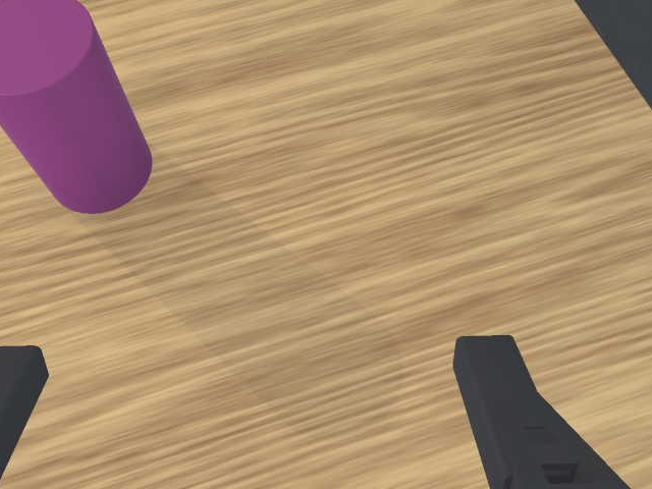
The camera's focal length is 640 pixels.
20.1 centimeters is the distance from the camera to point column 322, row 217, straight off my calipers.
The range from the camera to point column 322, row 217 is 20.1 centimeters.
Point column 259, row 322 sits 18.6 centimeters from the camera.
